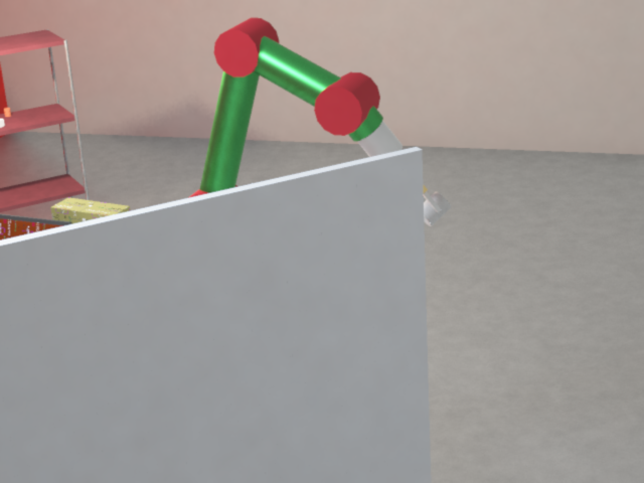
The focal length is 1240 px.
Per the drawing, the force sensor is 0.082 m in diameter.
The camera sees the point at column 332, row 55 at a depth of 6 m.
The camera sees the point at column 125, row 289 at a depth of 2 m.
